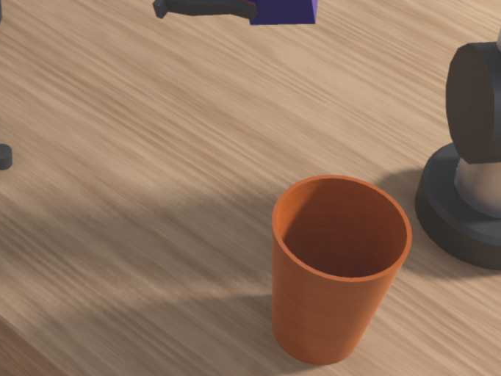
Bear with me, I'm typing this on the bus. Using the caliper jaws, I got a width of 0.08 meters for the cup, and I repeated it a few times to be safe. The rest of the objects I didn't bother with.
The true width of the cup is 0.08 meters.
